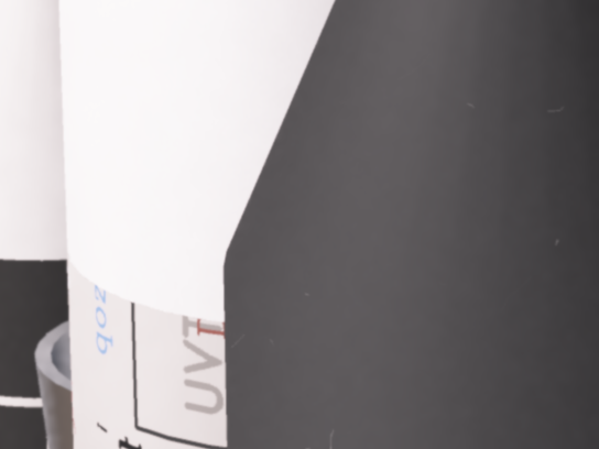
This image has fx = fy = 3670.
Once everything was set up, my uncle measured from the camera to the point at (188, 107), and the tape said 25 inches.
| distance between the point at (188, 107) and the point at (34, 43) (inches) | 9.3 |
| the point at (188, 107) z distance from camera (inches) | 25 |
